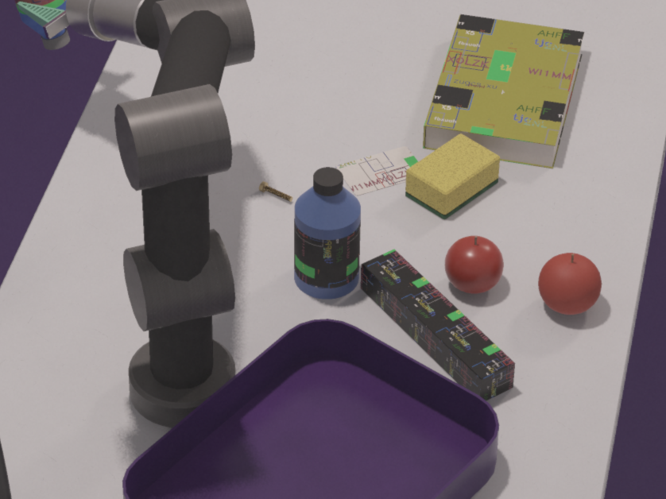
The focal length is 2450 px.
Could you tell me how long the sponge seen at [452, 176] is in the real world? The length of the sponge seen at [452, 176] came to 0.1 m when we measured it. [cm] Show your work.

True span: about 10.0 cm (from the question)
So the length is 10.0 cm.
